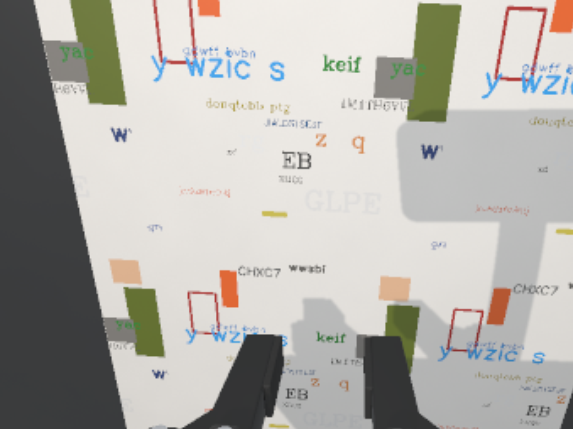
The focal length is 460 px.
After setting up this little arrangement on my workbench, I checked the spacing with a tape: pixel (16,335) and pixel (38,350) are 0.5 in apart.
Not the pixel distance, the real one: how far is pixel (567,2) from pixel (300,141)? 4.1 in.
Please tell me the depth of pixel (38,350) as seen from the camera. 9.8 in.
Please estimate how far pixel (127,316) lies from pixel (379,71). 6.4 in.
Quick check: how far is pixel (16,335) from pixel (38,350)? 0.5 in.
